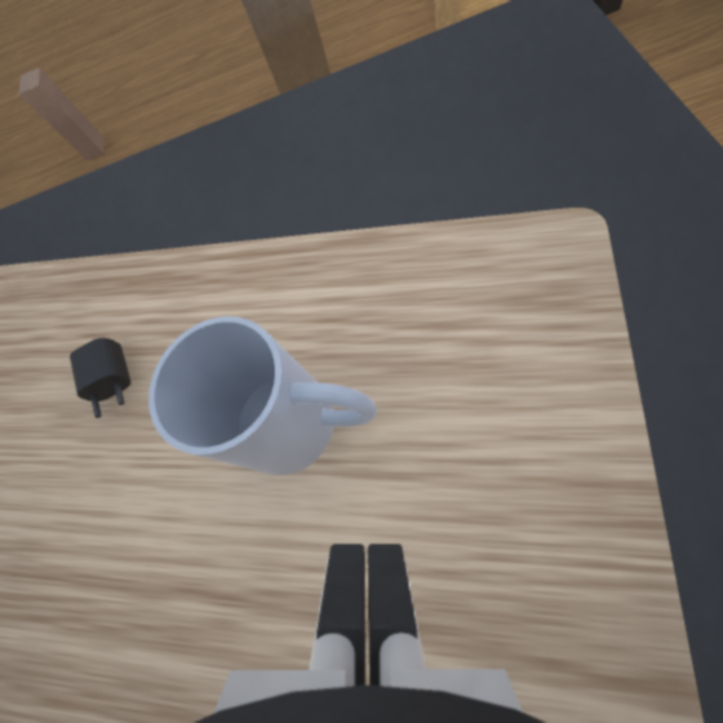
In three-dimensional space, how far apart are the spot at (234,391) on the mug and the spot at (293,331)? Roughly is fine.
0.06m.
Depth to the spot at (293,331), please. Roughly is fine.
0.3m.
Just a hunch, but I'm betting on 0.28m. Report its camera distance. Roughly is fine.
0.3m.
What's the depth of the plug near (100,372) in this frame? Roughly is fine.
0.29m.
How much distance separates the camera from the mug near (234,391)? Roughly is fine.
0.27m.
